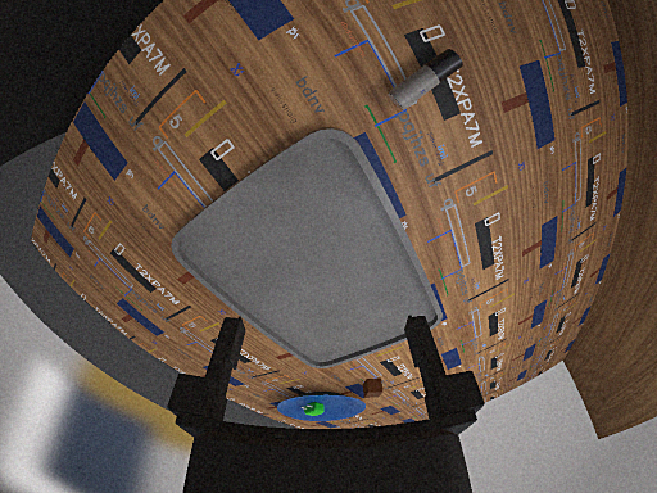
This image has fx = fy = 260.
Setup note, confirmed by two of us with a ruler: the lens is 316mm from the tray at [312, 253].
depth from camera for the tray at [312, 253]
316mm from the camera.
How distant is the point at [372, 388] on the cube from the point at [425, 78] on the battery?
580mm
